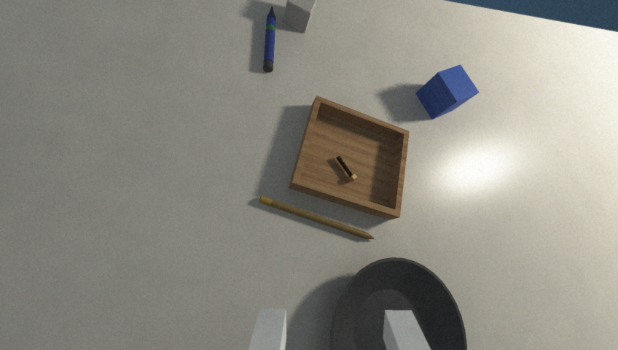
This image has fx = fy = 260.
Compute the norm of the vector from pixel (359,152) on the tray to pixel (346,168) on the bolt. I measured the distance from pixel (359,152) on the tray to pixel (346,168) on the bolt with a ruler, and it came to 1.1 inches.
1.1 inches.
